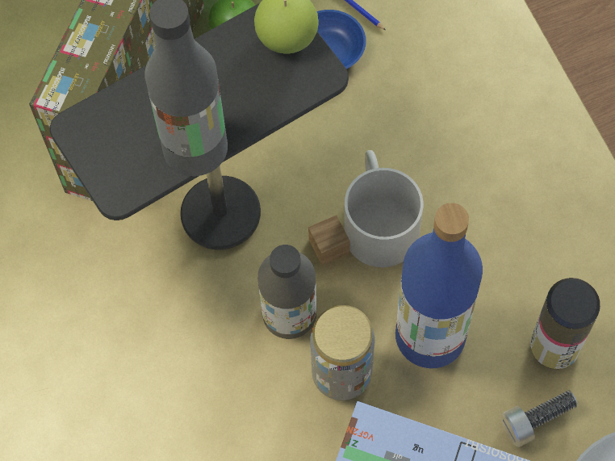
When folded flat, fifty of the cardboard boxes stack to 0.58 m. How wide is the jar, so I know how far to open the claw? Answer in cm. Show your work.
Distance from the camera: about 133.9 cm
Opposite edges: (311, 352), (373, 352)
Size in pixels = 373 - 311 = 62 px
Focal length: about 1370 px
Physical size = distance from the camera * size in pixels / focal length = 133.9 * 62 / 1370 = 6.1 cm
